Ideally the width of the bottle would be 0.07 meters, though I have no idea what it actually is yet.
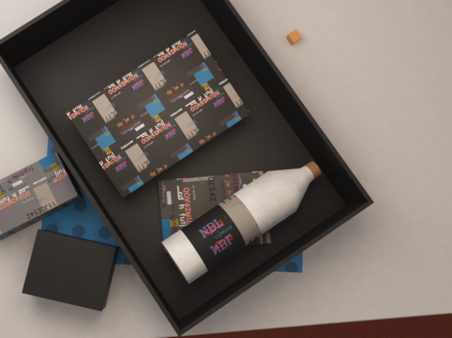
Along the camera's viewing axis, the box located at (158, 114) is 1.03 meters out.
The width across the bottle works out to 0.08 meters.
